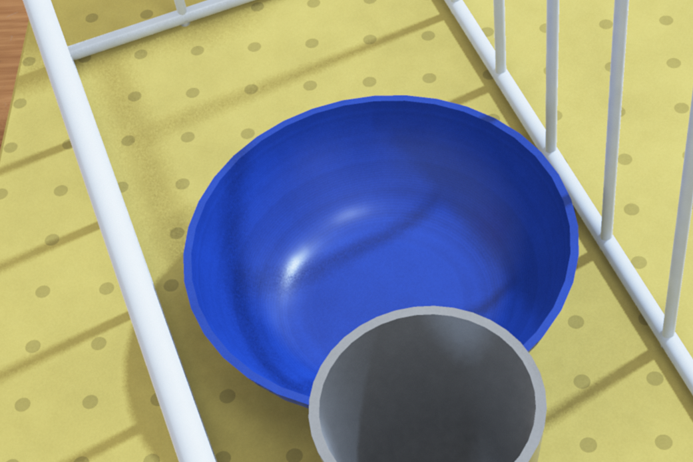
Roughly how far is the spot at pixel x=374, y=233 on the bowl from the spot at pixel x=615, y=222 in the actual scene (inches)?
4 in
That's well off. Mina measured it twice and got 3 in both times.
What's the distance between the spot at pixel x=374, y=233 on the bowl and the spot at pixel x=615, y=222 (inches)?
3 in
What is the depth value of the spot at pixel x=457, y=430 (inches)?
14 in
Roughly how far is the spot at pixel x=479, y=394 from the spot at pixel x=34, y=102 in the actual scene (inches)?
9 in
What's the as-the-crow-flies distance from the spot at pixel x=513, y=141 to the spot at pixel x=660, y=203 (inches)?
2 in
